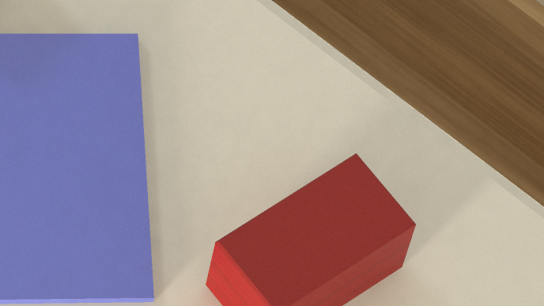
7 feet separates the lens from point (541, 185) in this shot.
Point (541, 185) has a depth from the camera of 7 feet.
